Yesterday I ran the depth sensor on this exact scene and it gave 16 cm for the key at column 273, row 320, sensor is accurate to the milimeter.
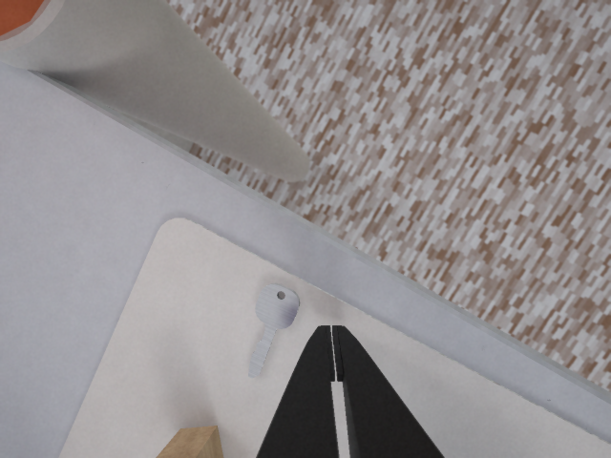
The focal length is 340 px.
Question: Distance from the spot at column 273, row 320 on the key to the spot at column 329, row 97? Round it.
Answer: It comes to 76 cm.

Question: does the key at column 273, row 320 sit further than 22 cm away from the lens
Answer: no

